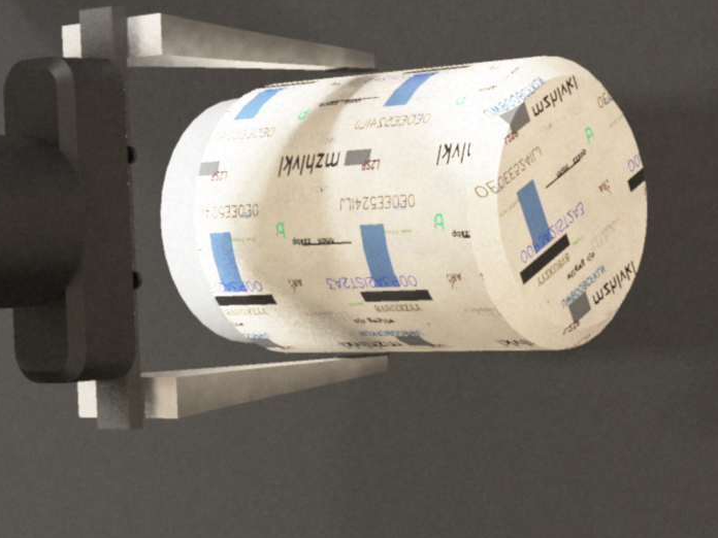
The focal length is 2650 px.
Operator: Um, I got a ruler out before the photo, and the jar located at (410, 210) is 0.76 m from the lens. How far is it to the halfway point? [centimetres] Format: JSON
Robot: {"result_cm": 38}
